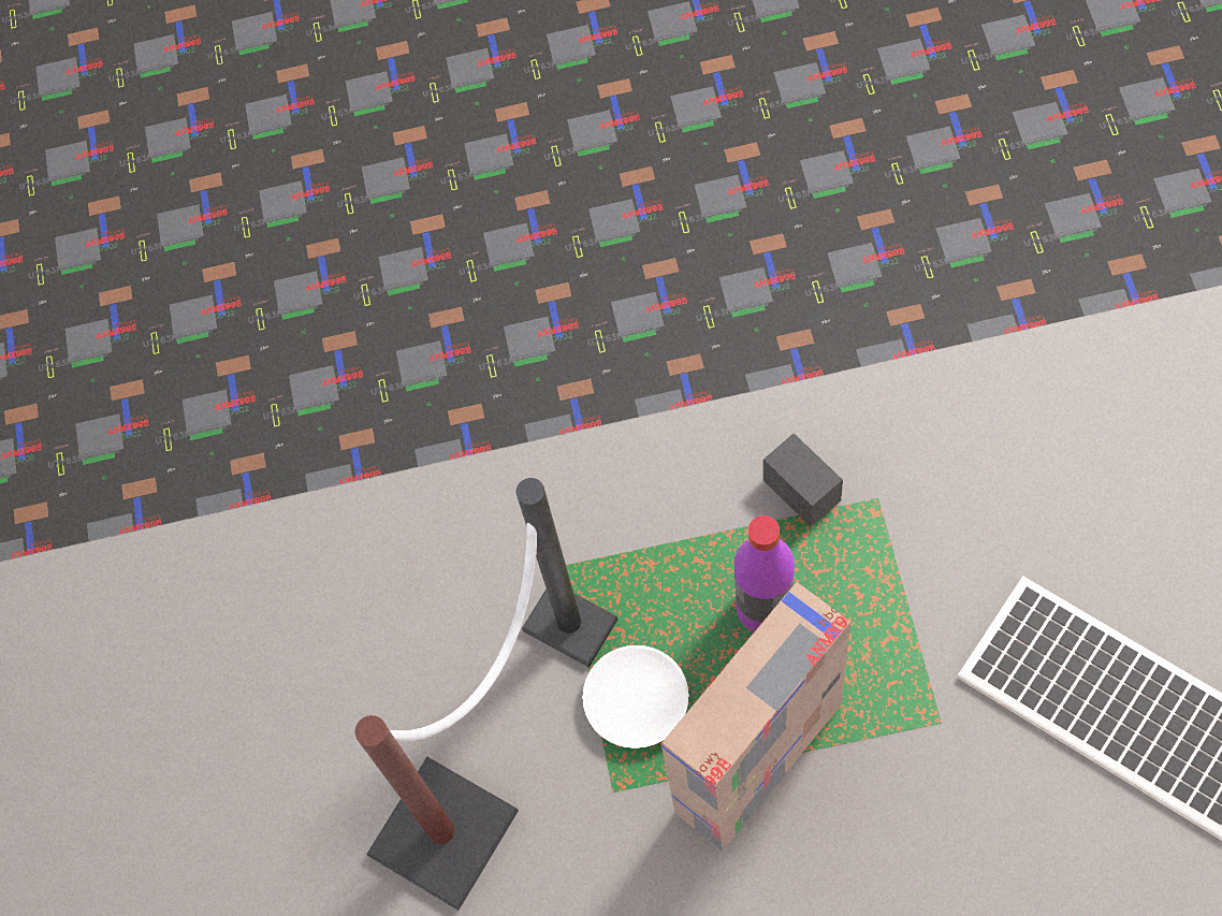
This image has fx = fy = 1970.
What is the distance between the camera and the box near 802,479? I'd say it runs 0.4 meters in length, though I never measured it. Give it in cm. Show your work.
Physical size ~ 8.8 cm
Edges: (773, 449), (831, 508)
Apparent size = sqrt((831 - 773)**2 + (508 - 449)**2) = 83 px
Depth = focal length * physical size / apparent size = 1970 * 8.8 / 83 = 208.9 cm
